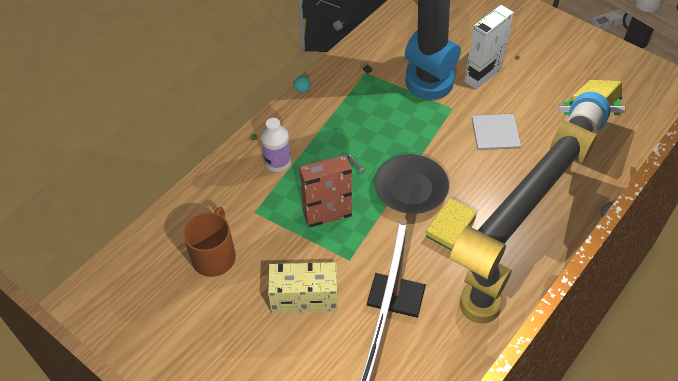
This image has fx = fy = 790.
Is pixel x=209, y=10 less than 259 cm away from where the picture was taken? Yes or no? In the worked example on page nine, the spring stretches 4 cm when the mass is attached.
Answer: no
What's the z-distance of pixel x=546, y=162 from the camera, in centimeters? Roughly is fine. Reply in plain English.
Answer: About 138 cm from the camera.
